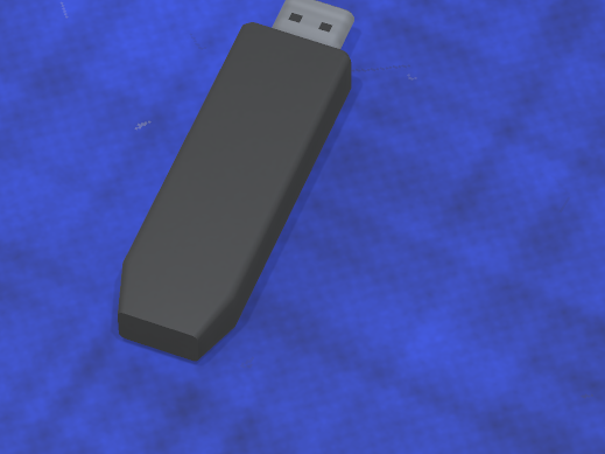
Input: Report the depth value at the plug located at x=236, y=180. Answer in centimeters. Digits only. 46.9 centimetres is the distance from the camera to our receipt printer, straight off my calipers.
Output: 65.6
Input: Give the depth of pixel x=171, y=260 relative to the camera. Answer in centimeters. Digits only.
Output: 65
